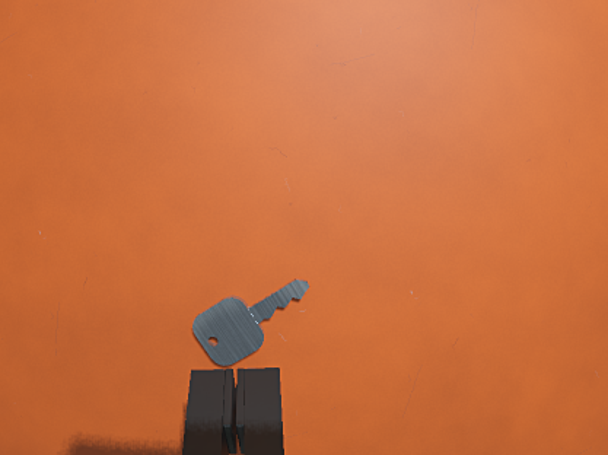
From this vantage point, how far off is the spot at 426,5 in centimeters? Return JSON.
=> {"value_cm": 15.5}
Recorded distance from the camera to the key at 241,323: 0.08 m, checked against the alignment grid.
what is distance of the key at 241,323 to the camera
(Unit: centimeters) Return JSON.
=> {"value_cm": 8}
